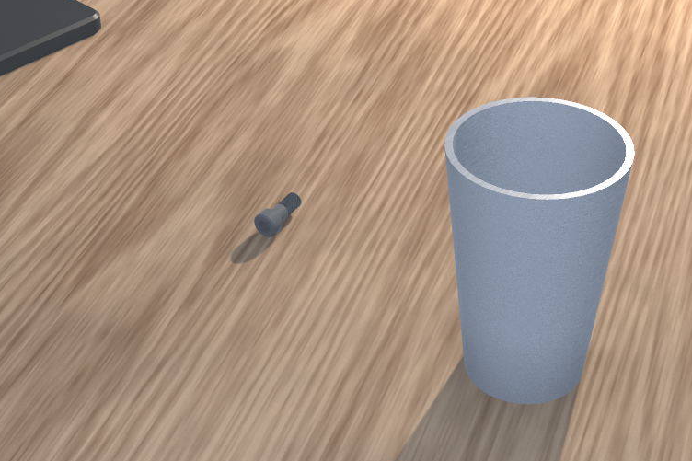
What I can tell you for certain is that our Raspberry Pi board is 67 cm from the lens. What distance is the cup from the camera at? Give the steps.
True size: about 6.0 cm
Edges: (453, 231), (606, 267)
Size in pixels = sqrt((606 - 453)^2 + (267 - 231)^2) = 157 px
Focal length: about 1450 px
Distance = focal length * true size / size in pixels = 1450 * 6.0 / 157 = 55.4 cm
